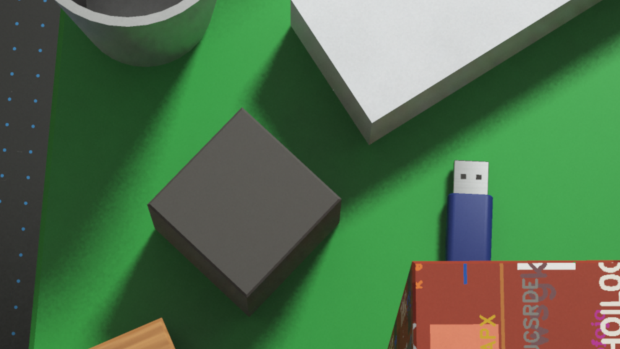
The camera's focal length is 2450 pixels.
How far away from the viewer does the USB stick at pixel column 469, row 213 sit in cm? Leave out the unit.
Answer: 84
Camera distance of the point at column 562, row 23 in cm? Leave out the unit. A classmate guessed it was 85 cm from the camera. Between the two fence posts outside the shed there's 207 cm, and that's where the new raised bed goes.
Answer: 86
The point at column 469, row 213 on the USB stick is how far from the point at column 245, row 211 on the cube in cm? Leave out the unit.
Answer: 8
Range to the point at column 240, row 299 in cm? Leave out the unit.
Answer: 81
